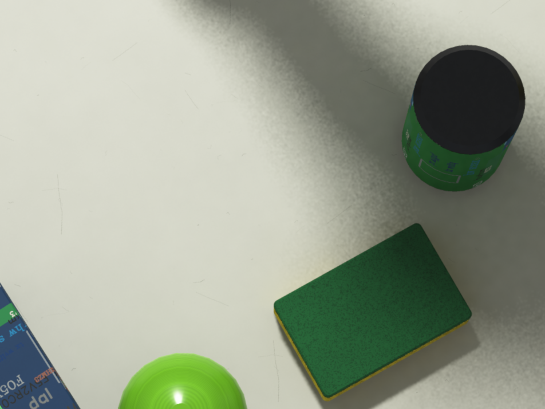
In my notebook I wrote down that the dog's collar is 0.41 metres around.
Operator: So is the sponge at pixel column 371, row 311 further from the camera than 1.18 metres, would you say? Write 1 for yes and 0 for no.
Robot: 1
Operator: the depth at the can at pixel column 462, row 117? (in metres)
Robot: 1.33 metres.
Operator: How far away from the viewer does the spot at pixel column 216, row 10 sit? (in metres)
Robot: 1.47 metres.
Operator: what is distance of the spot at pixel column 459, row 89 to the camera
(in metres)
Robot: 1.34 metres.
